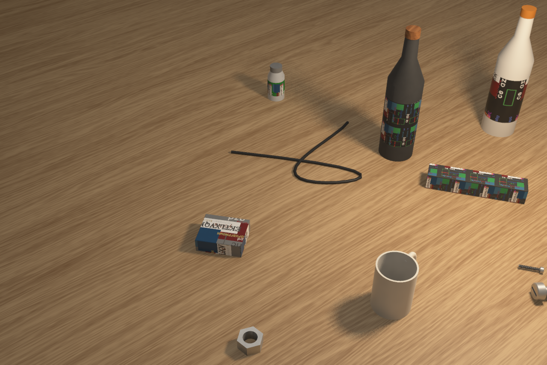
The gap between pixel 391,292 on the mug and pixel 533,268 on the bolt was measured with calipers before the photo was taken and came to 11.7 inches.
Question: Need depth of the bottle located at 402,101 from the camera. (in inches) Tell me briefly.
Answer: Depth: 50.9 inches.

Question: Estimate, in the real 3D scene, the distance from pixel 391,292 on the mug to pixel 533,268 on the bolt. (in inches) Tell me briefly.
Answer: It's 11.7 inches.

